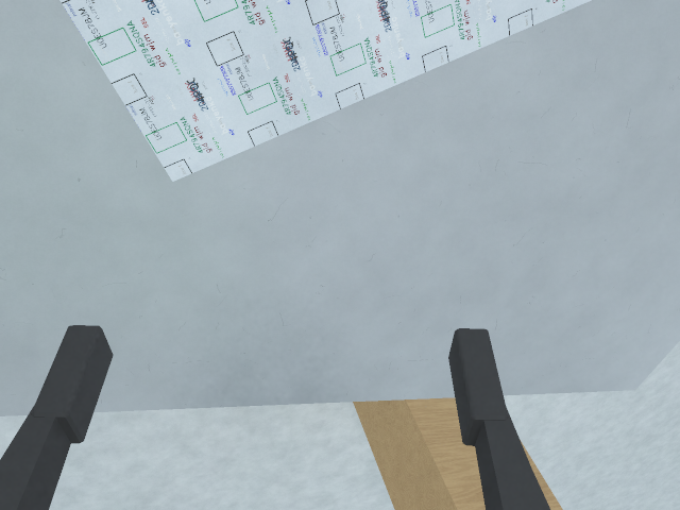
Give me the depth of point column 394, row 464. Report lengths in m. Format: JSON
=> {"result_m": 1.426}
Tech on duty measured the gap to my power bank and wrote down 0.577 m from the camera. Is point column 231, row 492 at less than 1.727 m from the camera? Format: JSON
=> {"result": false}
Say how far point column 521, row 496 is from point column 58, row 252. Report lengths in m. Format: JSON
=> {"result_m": 0.304}
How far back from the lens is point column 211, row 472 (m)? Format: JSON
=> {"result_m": 1.934}
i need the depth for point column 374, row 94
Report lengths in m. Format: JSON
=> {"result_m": 0.322}
